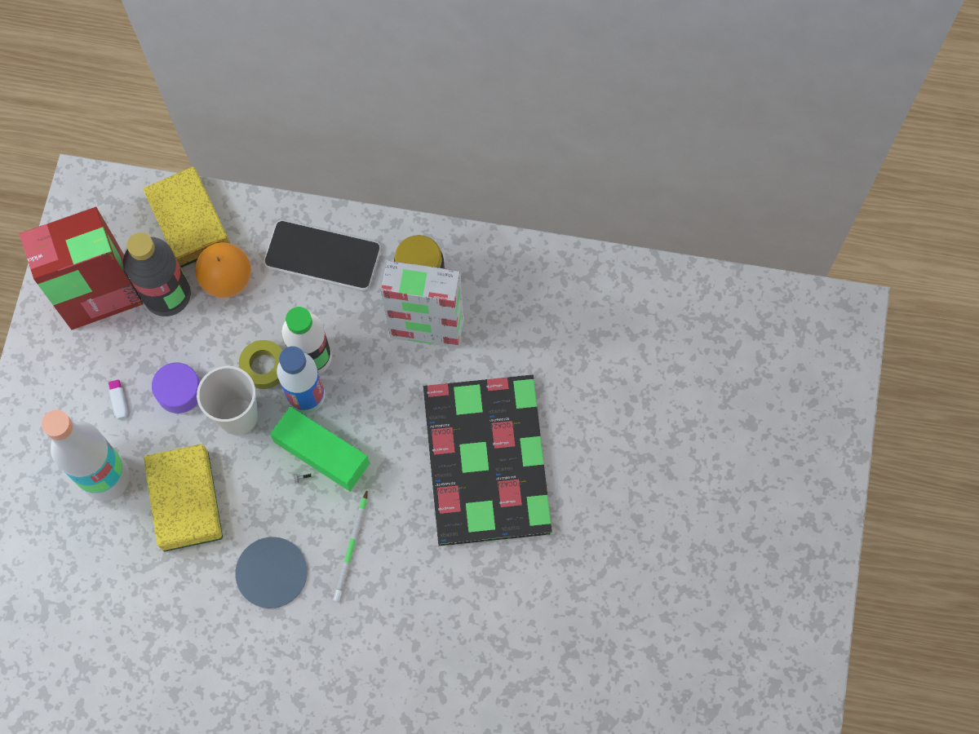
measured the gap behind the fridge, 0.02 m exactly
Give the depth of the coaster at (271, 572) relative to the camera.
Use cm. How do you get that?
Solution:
Real size ≈ 8.4 cm
Edges: (245, 598), (296, 547)
Size in the image = √((296 - 245)² + (598 - 547)²) = 72 px
Focal length ≈ 1630 px
Depth = focal length · real size / size in the image = 1630 · 8.4 / 72 = 190.2 cm
